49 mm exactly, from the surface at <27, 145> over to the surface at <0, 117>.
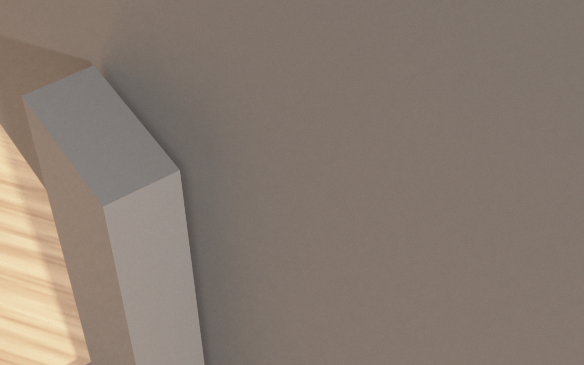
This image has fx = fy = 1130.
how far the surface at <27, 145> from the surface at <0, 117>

49 mm

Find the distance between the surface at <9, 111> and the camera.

700 mm

